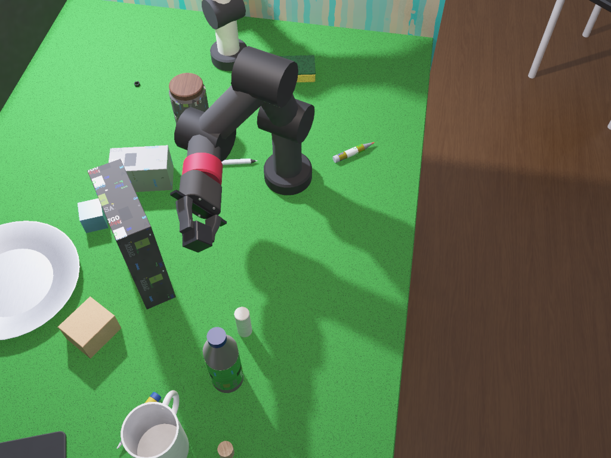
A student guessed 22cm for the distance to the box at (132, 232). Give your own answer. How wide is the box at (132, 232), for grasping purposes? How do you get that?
Depth ≈ 103.4 cm
Opposite edges: (115, 240), (150, 226)
Size in pixels = √((150 − 115)² + (240 − 226)²) = 38 px
Focal length ≈ 650 px
True size = depth × size in pixels / focal length = 103.4 × 38 / 650 = 6.0 cm
